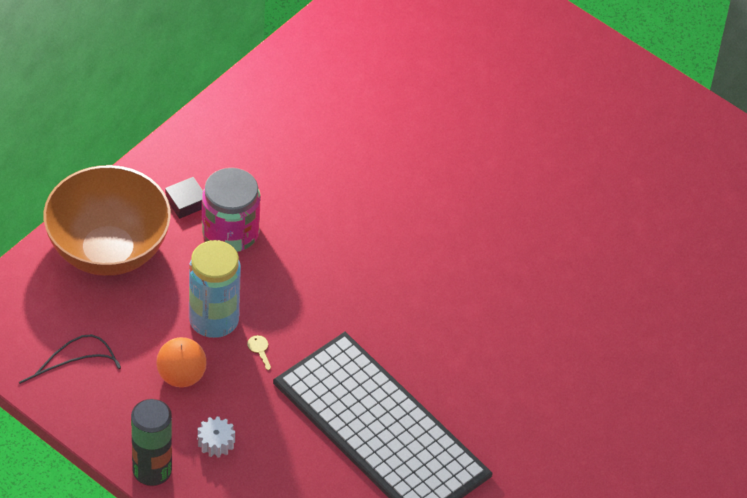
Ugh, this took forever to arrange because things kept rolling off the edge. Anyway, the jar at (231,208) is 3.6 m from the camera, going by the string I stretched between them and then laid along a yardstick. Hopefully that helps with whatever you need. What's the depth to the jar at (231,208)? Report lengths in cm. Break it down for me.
Depth ≈ 360.0 cm (given)
There's nothing to calculate: the depth is 360.0 cm.
